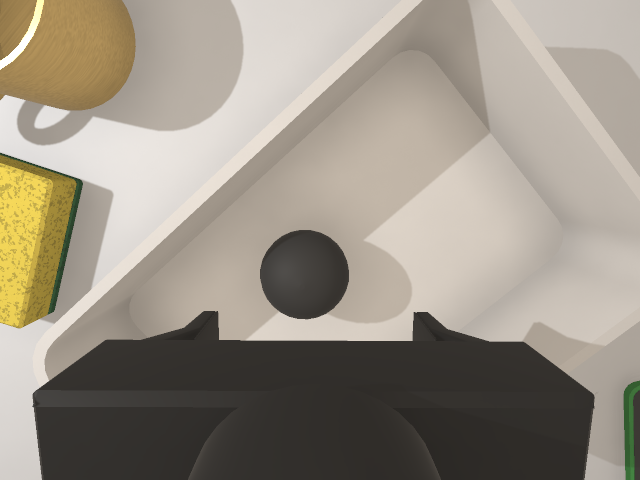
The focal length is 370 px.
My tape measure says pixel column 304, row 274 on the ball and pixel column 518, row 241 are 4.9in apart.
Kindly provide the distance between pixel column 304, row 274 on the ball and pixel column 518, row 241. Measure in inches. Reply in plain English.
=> Measured in 3D, the distance from pixel column 304, row 274 on the ball to pixel column 518, row 241 is 4.9in.
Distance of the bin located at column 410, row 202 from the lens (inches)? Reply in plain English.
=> Seen from the camera, the bin located at column 410, row 202 lies at a depth of 7.9in.
